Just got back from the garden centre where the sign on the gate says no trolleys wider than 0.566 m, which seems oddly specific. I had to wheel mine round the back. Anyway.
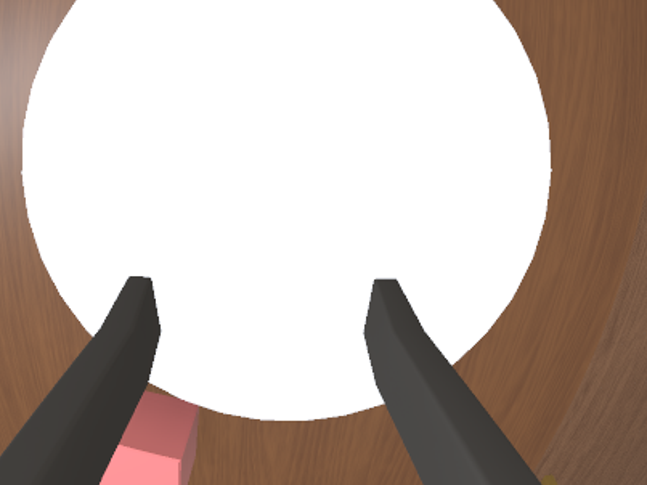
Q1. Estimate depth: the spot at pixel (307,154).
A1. It's about 0.186 m away.

